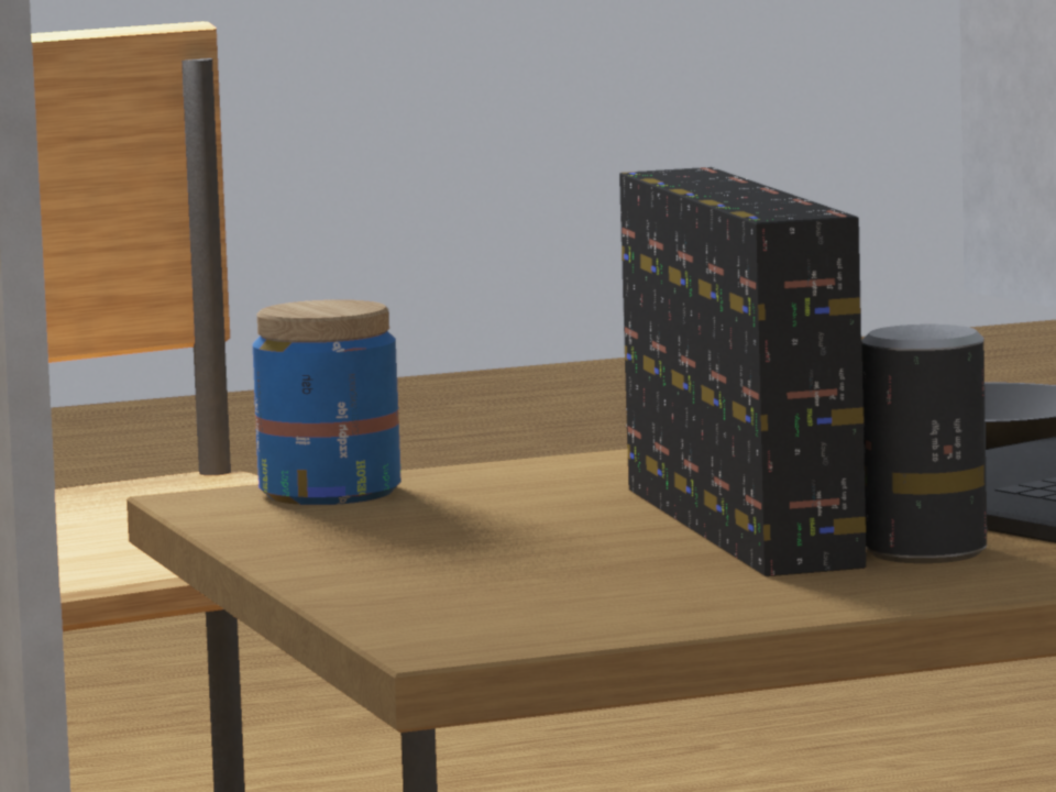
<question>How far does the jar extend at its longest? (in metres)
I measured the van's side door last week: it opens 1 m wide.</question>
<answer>0.12</answer>
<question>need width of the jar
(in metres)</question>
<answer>0.08</answer>
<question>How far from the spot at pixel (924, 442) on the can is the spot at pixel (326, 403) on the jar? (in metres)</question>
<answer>0.4</answer>
